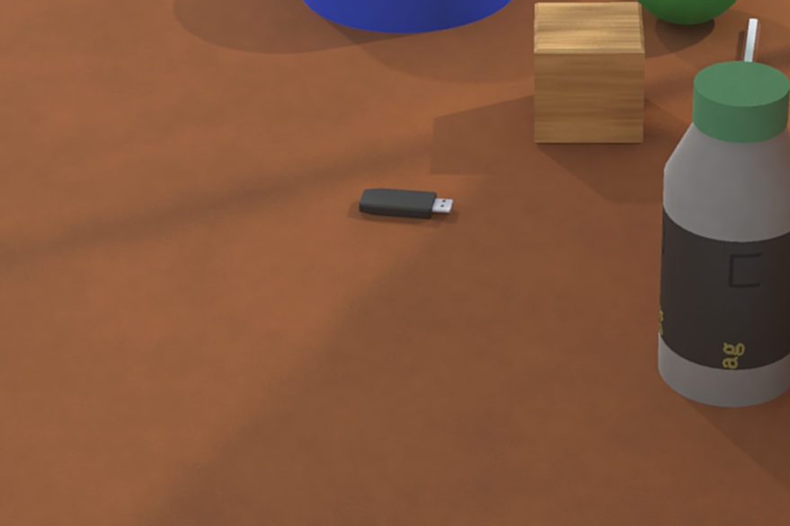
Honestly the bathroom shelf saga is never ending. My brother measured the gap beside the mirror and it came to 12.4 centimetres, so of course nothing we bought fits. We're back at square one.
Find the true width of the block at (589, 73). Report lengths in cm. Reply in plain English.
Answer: About 4.3 centimetres.
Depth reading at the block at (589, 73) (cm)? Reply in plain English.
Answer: It's roughly 86.6 centimetres from the lens.
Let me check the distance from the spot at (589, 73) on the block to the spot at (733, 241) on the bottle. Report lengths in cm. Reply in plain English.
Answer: Roughly 18 centimetres in a straight line.
